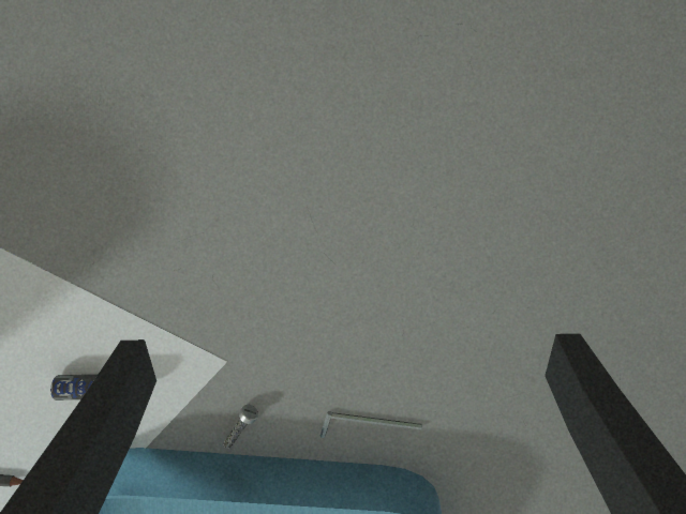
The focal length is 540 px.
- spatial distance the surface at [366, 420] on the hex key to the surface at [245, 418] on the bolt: 0.08m
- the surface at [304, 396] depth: 0.33m
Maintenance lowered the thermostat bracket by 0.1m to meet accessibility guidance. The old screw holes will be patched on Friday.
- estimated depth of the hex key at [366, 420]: 0.34m
